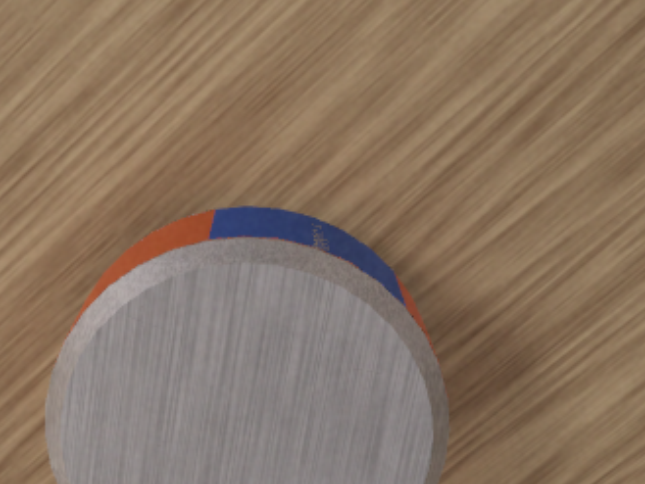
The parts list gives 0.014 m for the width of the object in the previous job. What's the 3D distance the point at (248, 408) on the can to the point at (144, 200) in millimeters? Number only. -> 55
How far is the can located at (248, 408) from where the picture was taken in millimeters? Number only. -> 219
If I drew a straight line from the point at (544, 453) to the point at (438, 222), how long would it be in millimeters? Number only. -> 65
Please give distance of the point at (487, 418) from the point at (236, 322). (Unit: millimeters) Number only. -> 78
